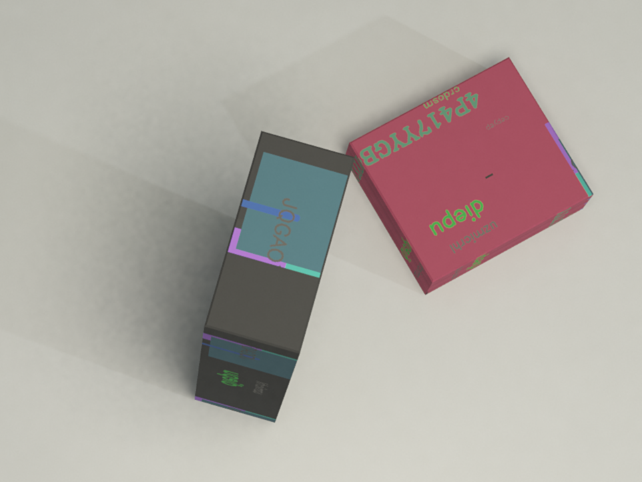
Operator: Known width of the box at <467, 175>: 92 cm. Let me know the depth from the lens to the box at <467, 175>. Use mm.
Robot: 1042 mm
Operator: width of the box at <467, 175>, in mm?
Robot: I think there's been a mix-up: it looks like 92 mm, not 92 cm.
